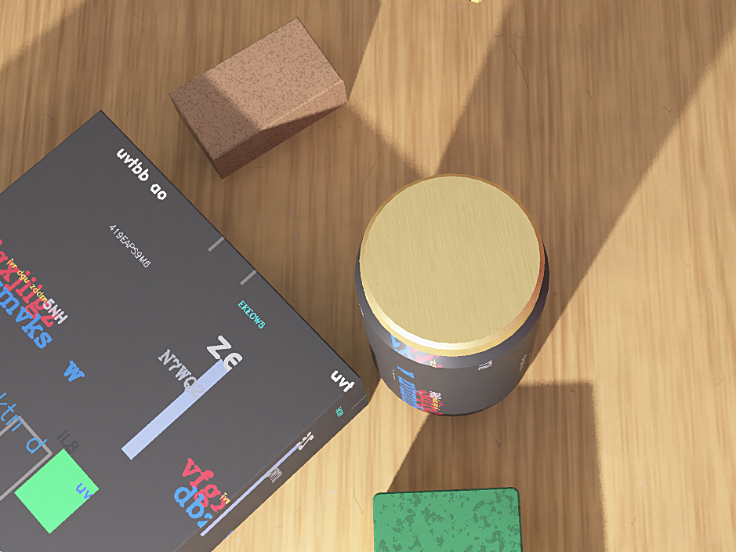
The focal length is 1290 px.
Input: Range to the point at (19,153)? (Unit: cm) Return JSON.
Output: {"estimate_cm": 67.6}
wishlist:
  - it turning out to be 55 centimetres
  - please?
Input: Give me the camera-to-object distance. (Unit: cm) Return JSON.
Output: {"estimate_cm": 67.6}
